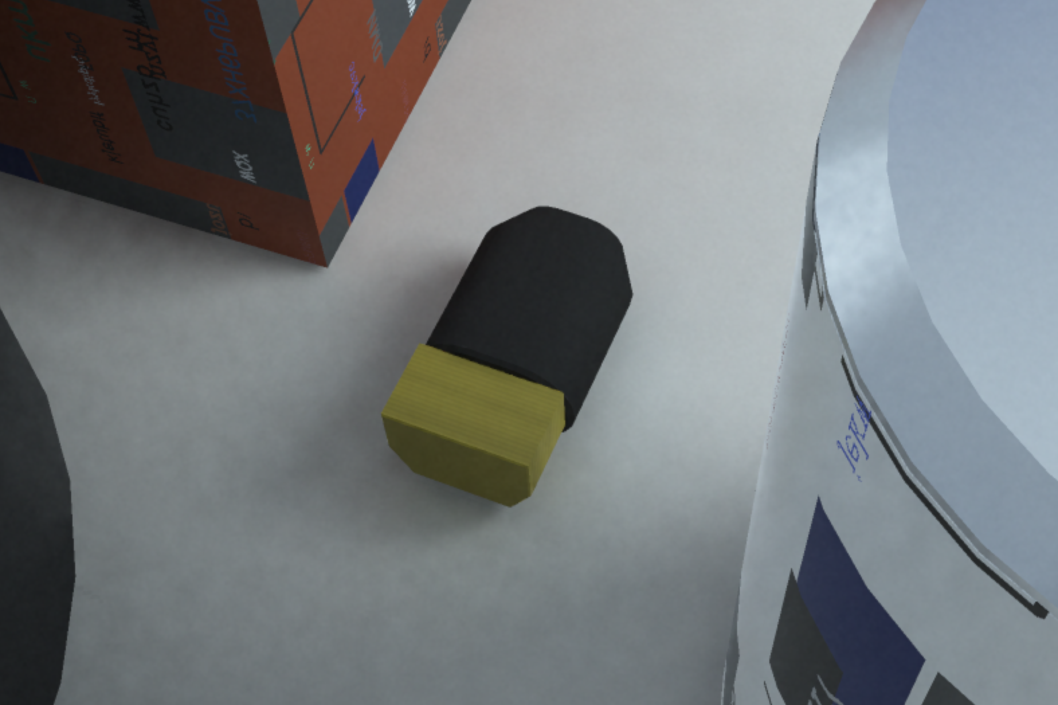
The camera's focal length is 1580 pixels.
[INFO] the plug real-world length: 41 mm
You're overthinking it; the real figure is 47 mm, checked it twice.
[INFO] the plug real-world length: 47 mm
